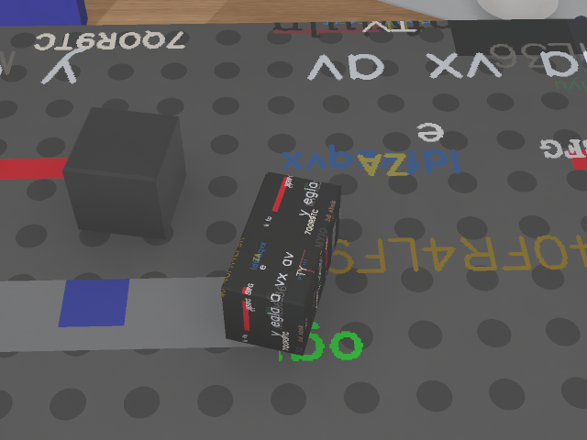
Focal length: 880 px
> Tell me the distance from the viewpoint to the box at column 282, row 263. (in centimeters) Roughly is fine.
37
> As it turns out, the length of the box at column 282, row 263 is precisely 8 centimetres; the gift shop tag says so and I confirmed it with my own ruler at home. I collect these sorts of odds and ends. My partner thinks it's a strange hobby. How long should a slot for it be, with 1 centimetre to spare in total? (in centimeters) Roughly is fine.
9
